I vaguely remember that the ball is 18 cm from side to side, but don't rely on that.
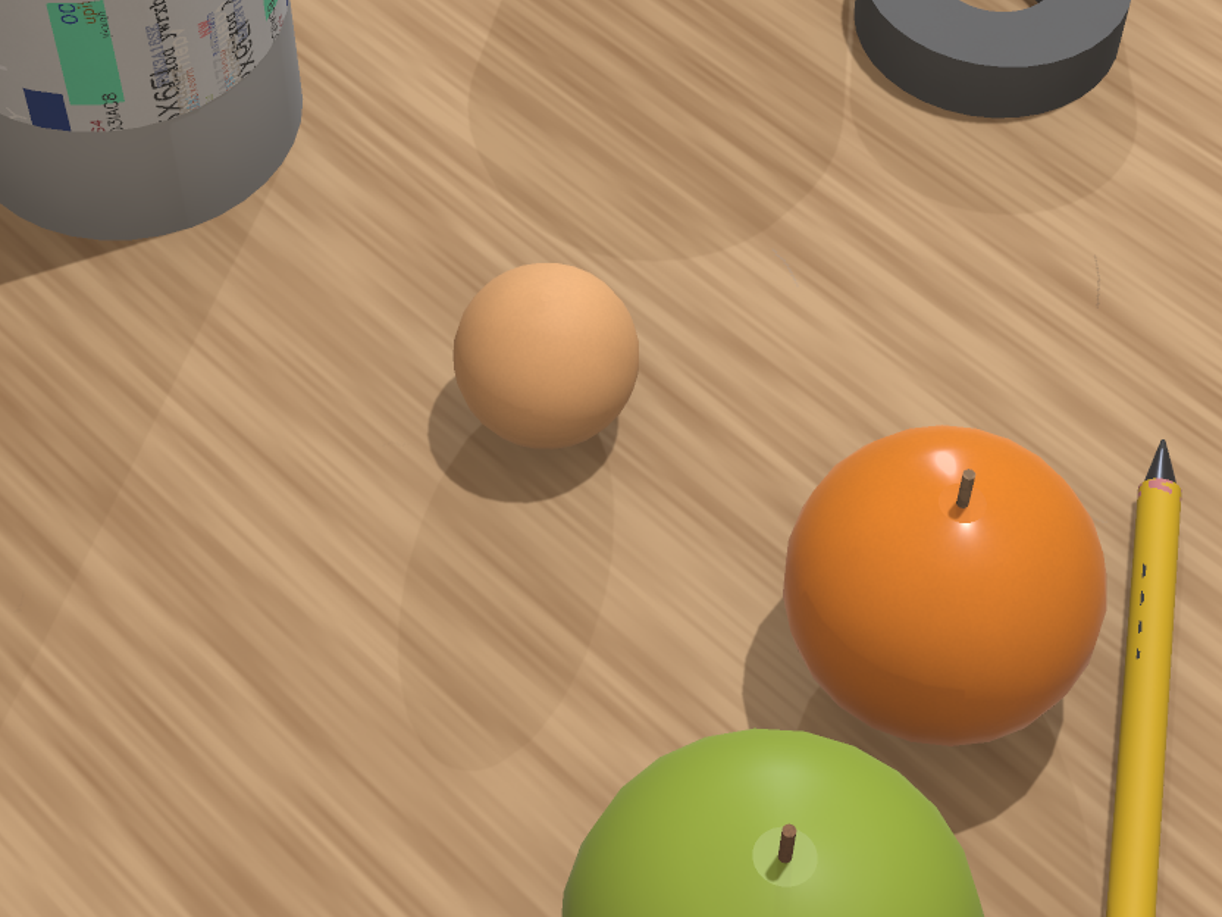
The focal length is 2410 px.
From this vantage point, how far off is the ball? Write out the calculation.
Physical size ≈ 4.1 cm
Endpoints: (454, 356), (638, 356)
Apparent size = 638 - 454 = 184 px
Depth = focal length * physical size / apparent size = 2410 * 4.1 / 184 = 53.7 cm
